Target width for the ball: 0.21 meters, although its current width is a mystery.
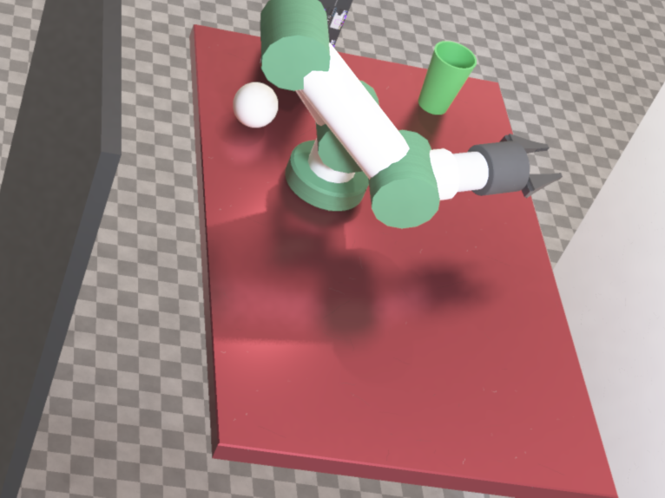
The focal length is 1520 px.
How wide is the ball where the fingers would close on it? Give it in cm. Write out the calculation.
Distance from the camera ≈ 222.5 cm
Edge pixels: (233, 104), (277, 104)
Span in the image = 277 - 233 = 44 px
True span = distance from the camera · span in the image / focal length = 222.5 · 44 / 1520 = 6.4 cm
